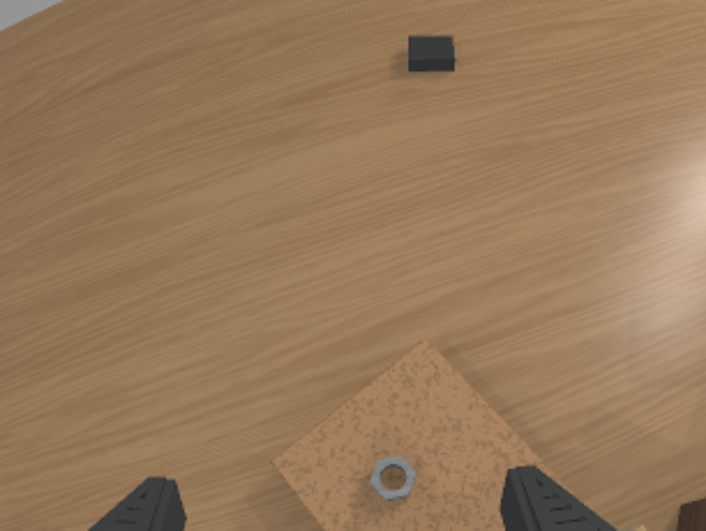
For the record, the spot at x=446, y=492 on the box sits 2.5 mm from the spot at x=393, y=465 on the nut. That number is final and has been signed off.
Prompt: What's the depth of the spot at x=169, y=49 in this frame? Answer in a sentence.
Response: I'd say 40.3 centimeters.

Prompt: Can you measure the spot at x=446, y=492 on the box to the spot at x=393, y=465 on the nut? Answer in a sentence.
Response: Roughly 2.5 centimeters. The 2.5 mm figure must have the wrong number or unit.

